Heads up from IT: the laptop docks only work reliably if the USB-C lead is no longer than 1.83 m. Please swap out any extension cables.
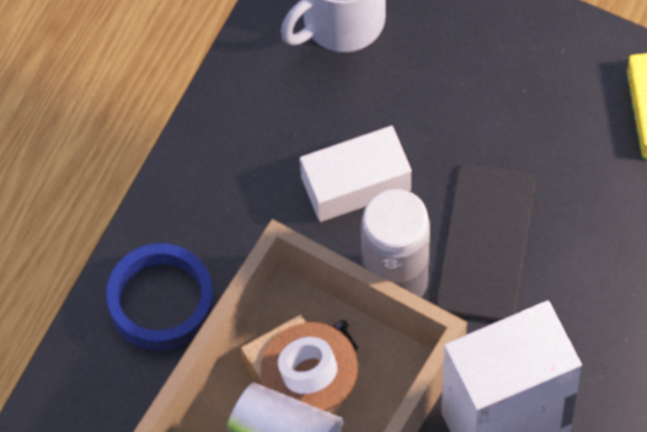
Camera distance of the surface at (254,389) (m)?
2.57

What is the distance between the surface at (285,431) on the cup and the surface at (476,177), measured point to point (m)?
0.33

